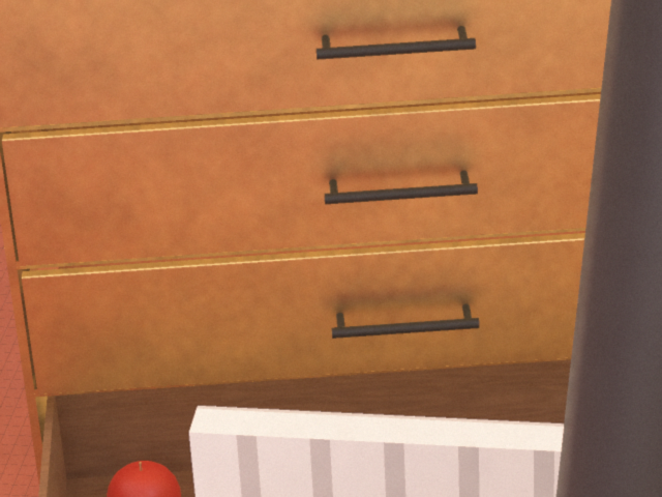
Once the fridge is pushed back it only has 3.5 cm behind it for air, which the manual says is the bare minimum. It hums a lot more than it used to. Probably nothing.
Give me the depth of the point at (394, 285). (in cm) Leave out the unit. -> 228.1
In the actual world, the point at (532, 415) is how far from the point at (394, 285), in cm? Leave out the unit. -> 27
